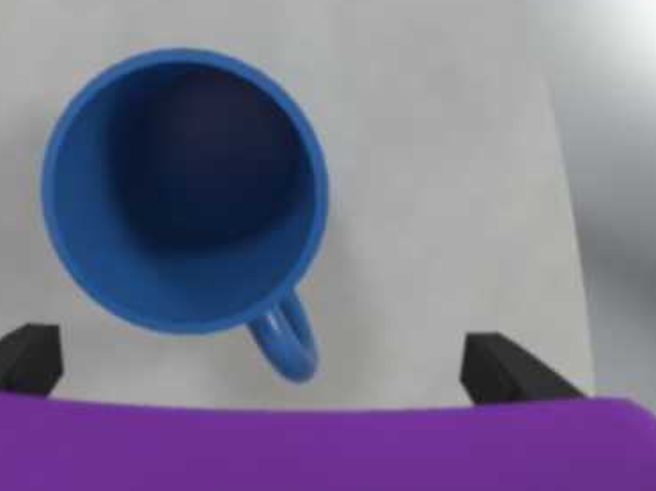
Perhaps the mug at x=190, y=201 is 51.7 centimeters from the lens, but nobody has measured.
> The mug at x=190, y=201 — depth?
22.6 centimeters.
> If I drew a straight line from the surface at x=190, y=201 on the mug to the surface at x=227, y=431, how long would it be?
16 centimeters.
